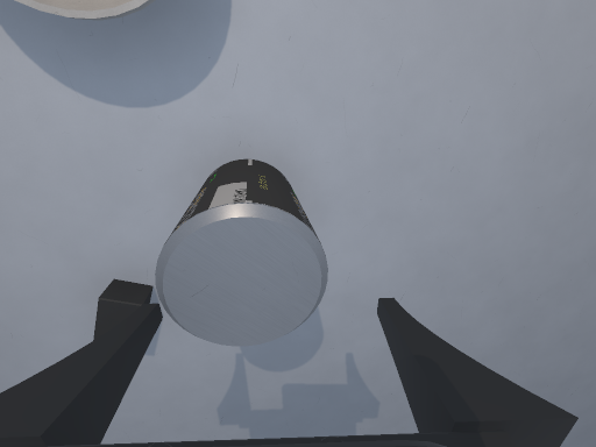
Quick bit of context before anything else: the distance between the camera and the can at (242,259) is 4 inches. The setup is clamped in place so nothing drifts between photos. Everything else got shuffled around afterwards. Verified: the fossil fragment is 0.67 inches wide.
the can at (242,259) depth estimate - 4 inches
